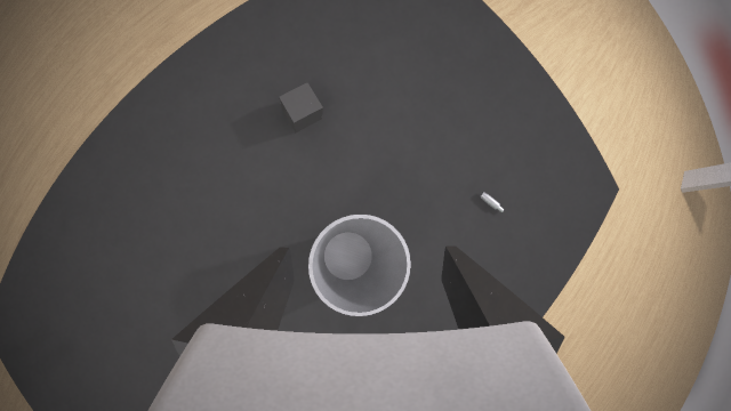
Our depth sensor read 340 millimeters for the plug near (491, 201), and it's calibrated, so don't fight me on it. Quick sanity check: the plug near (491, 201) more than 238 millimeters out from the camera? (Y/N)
Y
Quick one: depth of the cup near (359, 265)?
312 millimeters
